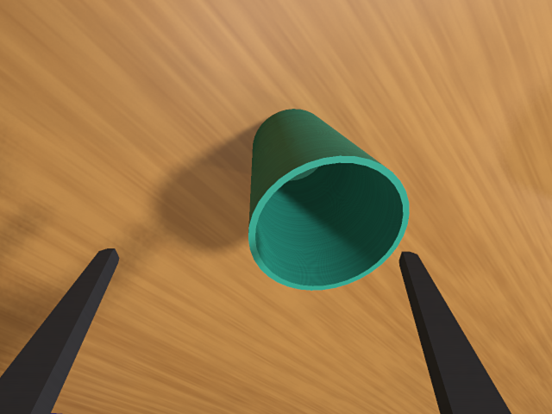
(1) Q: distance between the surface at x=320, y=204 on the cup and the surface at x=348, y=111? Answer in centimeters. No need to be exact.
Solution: It's about 6 cm.
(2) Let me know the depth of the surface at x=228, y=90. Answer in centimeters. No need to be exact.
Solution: Around 21 cm.
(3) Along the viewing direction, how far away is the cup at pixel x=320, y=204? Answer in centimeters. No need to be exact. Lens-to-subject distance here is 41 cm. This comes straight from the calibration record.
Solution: That's given as 41 cm.
